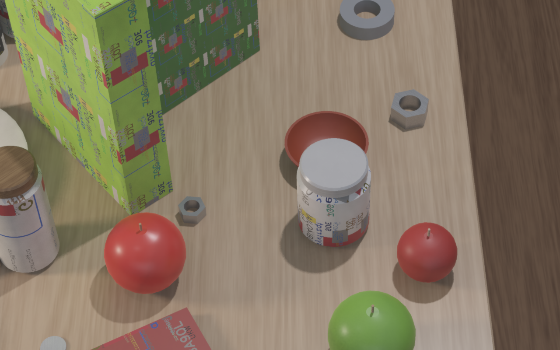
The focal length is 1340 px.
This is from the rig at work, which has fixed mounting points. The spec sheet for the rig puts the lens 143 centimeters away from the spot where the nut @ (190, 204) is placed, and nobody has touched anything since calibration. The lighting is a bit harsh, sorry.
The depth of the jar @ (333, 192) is 132 centimeters.
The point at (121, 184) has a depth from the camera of 140 centimeters.
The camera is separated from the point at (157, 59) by 146 centimeters.
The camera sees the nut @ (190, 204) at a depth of 143 centimeters.
